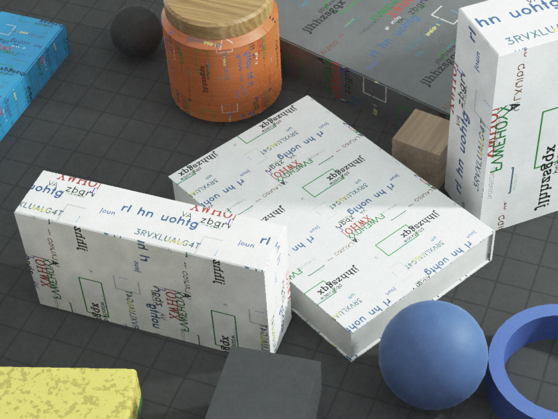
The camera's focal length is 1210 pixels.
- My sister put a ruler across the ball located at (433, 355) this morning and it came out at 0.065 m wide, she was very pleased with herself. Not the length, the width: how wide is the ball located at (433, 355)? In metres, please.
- You said it's 0.065 m.
